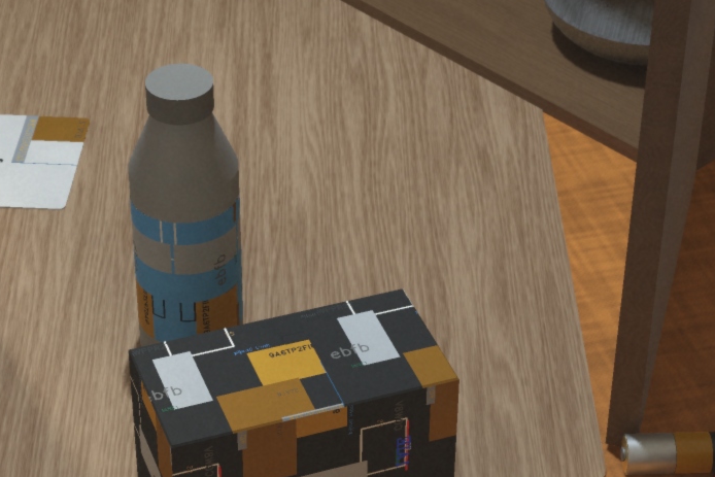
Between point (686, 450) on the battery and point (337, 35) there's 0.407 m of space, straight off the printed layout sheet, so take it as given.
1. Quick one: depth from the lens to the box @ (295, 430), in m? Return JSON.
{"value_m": 0.834}
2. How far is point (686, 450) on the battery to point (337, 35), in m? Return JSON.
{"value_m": 0.407}
